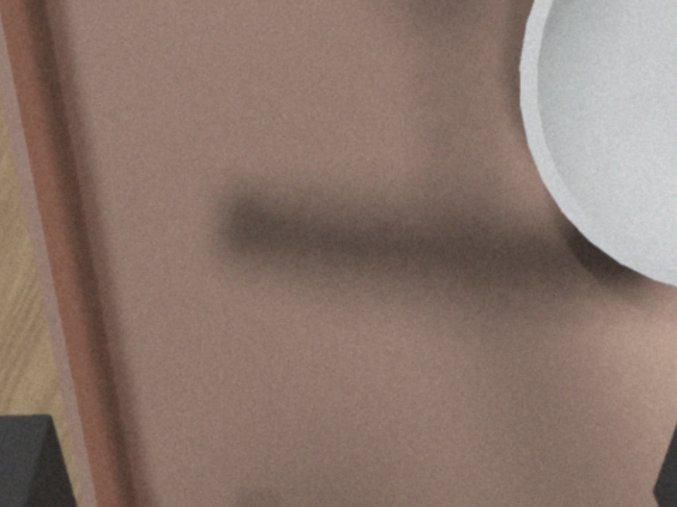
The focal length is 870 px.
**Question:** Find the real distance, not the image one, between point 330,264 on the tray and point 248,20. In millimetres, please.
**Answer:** Straight line: 56 millimetres.

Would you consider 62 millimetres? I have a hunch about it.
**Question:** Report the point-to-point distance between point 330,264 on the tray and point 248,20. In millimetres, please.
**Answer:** approx 56 millimetres

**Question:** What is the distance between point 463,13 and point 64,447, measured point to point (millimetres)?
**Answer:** Around 145 millimetres, point to point.

